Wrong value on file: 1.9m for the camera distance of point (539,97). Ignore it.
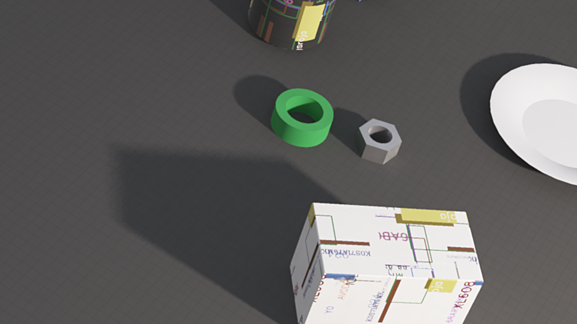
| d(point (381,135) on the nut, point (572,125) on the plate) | 0.19m |
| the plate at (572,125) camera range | 1.27m |
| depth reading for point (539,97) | 1.29m |
